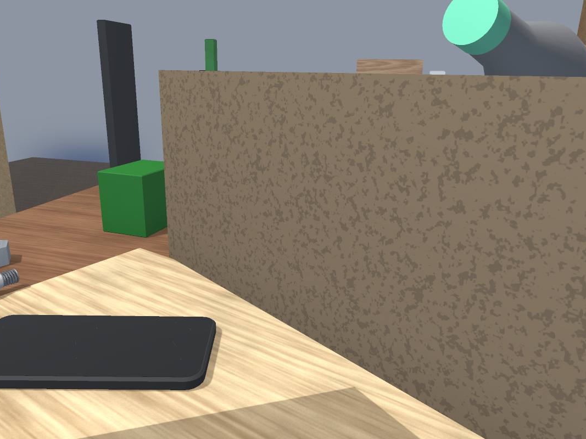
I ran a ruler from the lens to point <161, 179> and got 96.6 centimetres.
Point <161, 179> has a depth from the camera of 96.6 centimetres.
